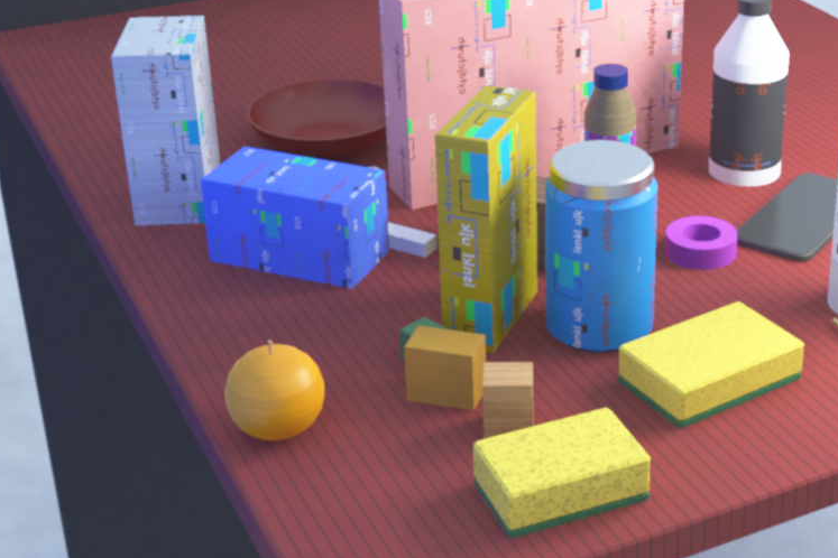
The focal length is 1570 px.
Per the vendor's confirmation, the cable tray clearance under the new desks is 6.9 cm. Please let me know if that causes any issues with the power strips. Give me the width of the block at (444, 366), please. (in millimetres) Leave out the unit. 56
